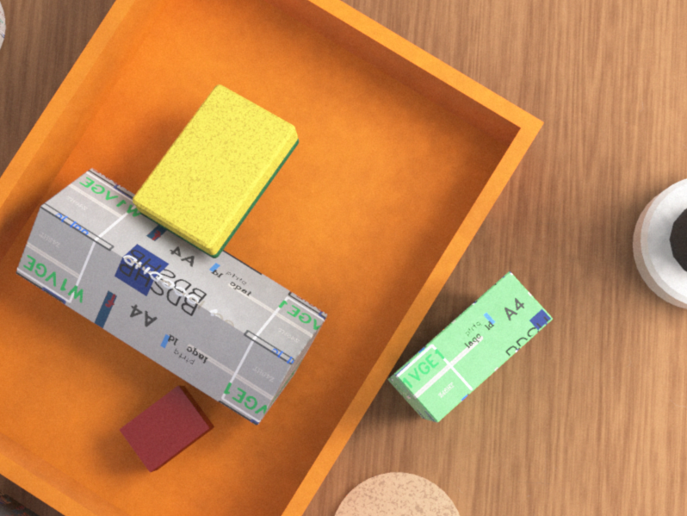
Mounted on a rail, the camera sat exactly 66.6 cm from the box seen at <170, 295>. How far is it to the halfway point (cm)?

33.3 cm

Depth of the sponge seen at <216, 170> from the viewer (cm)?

Around 68.5 cm

